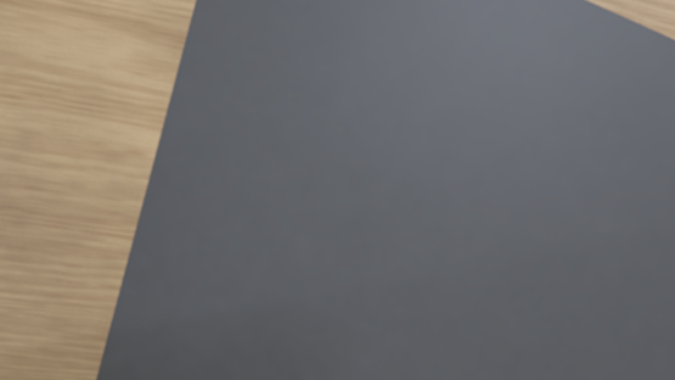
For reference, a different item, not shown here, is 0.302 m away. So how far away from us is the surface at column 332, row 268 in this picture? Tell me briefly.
Maybe 0.211 m.
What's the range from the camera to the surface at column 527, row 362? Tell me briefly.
About 0.227 m from the camera.
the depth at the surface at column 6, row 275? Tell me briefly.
Roughly 0.208 m from the viewpoint.
